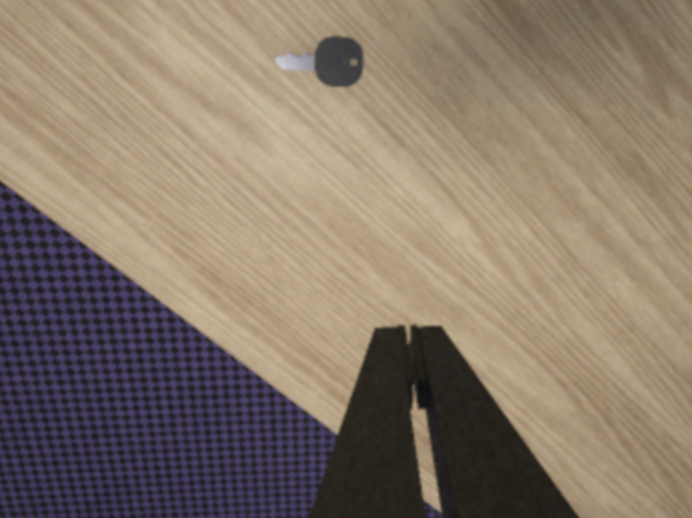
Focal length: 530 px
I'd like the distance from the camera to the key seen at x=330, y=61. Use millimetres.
255mm
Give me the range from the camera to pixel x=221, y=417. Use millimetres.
1249mm
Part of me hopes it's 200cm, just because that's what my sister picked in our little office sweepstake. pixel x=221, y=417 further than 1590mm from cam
no
